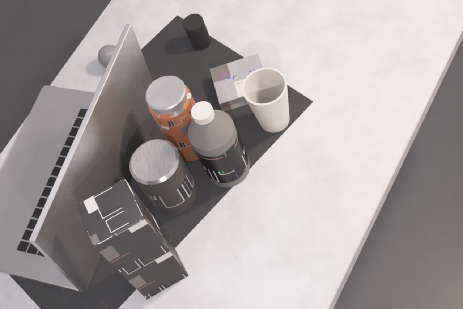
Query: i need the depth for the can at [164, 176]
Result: 993 mm
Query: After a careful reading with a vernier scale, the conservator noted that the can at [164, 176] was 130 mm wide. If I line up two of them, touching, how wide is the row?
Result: 260 mm
